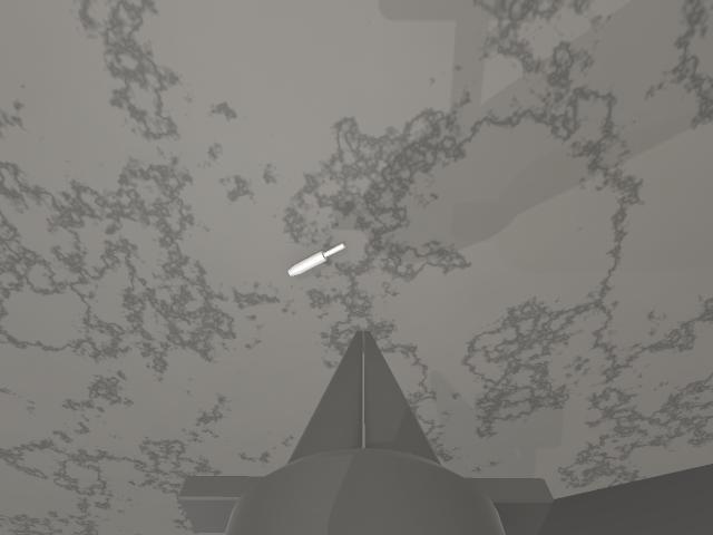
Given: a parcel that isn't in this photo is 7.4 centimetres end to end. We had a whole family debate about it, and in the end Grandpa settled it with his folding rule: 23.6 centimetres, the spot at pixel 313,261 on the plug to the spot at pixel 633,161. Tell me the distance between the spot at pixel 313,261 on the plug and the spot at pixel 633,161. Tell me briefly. I'll go with the given 23.6 centimetres.
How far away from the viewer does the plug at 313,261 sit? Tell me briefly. 25 centimetres from the camera.
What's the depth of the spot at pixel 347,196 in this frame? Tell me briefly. 23.4 centimetres.
